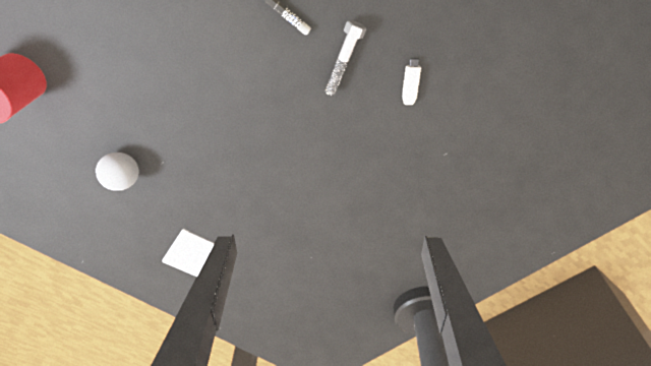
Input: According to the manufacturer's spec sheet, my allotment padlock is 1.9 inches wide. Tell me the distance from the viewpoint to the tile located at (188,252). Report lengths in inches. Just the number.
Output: 20.7
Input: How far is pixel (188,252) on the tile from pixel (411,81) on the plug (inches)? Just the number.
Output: 13.6
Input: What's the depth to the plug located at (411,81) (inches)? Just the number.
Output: 14.8
